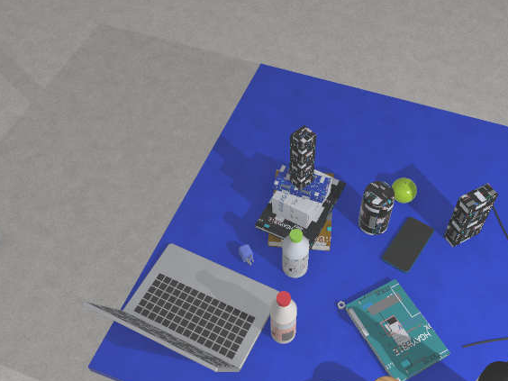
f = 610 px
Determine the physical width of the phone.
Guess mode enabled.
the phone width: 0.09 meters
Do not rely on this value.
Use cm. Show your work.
Distance ≈ 154.3 cm
Edges: (395, 236), (420, 252)
Size in pixels = √((420 - 395)² + (252 - 236)²) = 30 px
Actual size = distance × size in pixels / focal length = 154.3 × 30 / 610 = 7.6 cm
